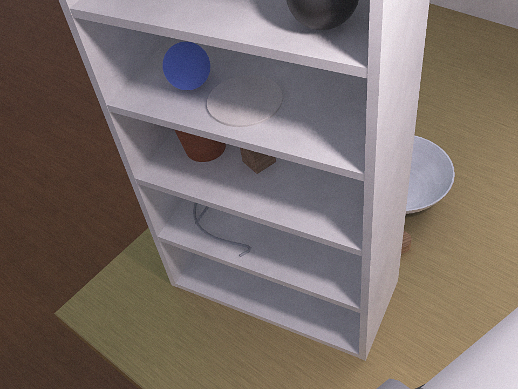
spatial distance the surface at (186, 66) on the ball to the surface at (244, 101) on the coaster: 3.1 in
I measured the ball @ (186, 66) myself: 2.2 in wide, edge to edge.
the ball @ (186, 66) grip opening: 2.2 in
